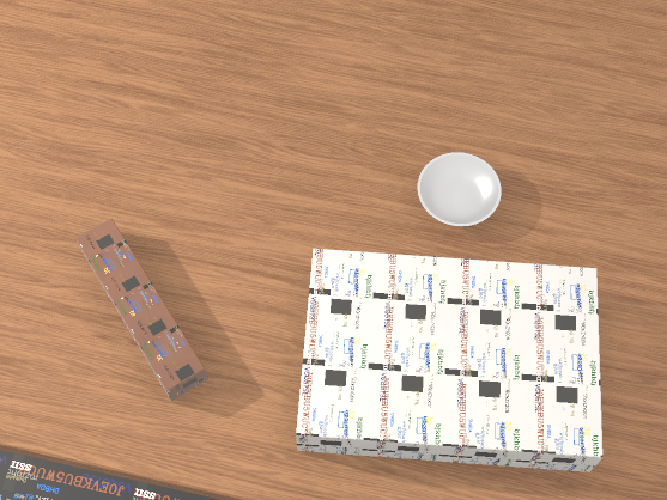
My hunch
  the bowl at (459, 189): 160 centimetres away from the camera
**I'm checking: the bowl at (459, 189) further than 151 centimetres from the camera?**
no

